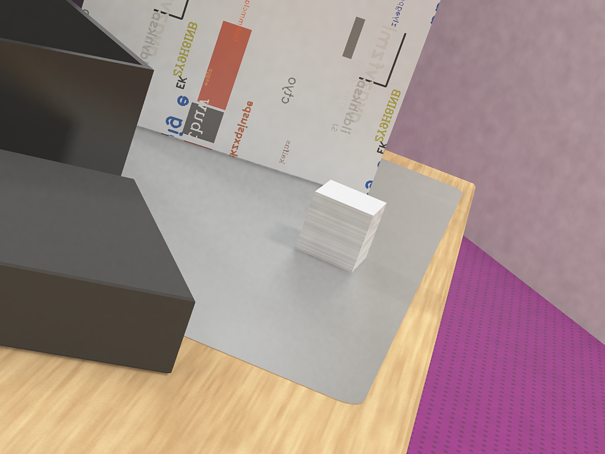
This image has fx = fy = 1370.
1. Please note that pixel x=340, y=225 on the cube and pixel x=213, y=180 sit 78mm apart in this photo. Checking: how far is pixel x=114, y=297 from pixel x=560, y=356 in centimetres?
Straight line: 264.5 cm.
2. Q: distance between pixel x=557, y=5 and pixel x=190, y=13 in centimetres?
288.7 cm
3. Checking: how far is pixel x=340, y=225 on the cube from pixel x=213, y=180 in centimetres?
It comes to 7.8 cm.
